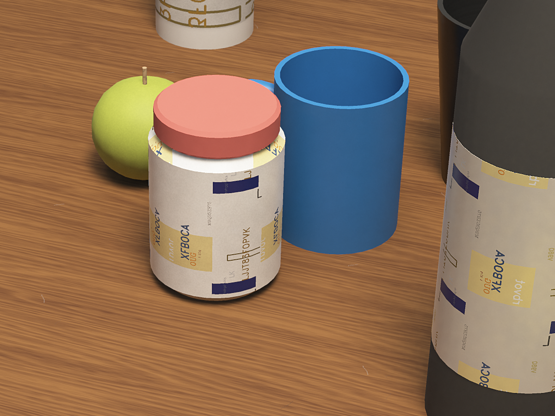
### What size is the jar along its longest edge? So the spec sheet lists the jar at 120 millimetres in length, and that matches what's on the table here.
120 millimetres

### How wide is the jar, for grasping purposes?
70 millimetres

